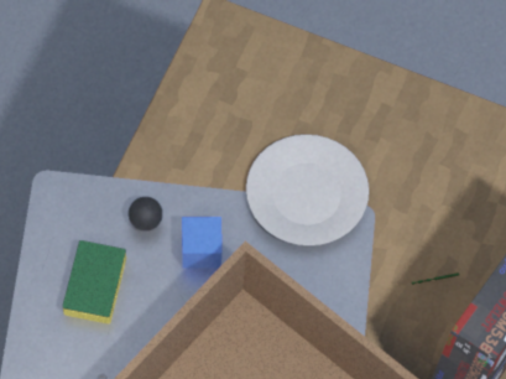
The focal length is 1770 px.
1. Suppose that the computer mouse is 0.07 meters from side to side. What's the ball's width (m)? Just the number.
0.04
